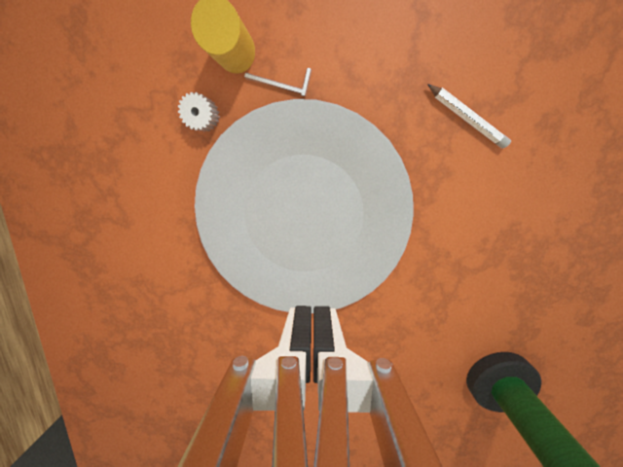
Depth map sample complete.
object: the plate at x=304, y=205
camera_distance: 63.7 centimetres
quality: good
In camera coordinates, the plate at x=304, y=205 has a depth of 63.7 centimetres.
